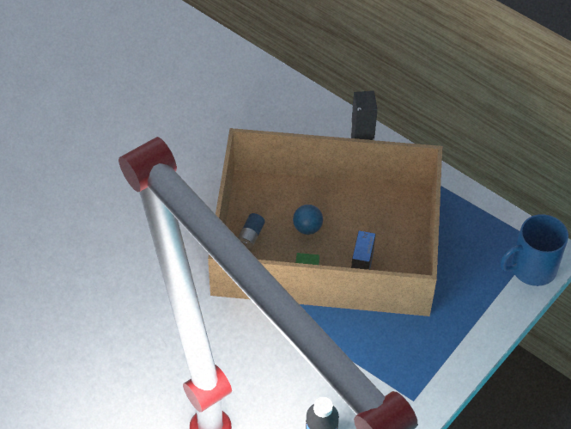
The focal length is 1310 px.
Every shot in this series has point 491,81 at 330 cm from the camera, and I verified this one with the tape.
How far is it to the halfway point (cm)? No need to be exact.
165 cm
